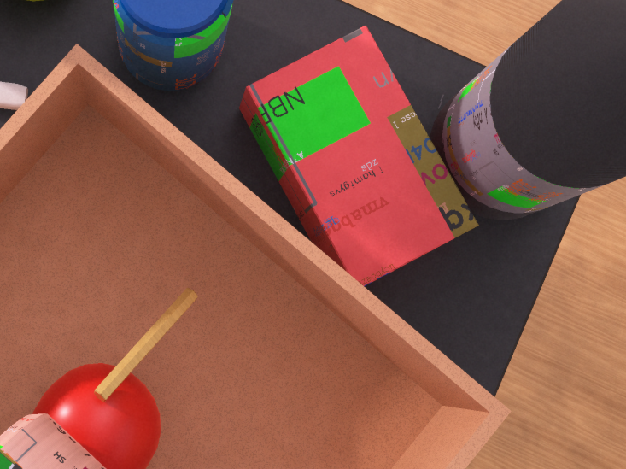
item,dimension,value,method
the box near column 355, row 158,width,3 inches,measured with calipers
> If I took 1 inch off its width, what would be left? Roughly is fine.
2 inches
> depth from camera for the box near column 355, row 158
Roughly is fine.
about 25 inches
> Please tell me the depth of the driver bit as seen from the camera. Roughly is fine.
about 25 inches
